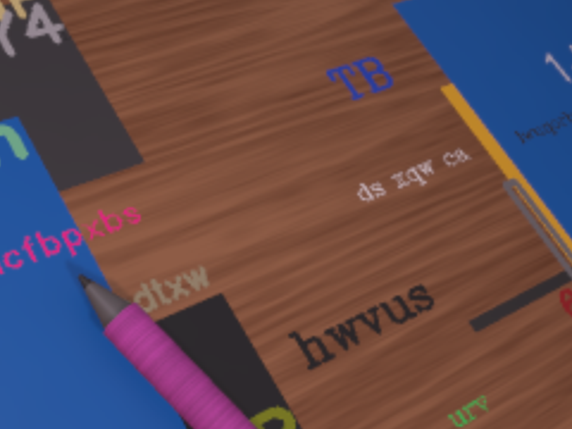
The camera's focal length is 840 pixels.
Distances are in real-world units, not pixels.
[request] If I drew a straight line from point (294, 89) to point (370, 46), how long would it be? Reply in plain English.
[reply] Going straight from point (294, 89) to point (370, 46) covers 4.7 cm.
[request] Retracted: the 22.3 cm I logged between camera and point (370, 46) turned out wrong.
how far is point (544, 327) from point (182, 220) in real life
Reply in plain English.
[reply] Taking depth into account, point (182, 220) and point (544, 327) are 14.2 cm apart.
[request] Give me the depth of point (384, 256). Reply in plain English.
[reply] Along the camera's viewing axis, point (384, 256) is 31.9 cm out.
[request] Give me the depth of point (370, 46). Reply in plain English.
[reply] Measured from the camera, point (370, 46) is 37.2 cm away.
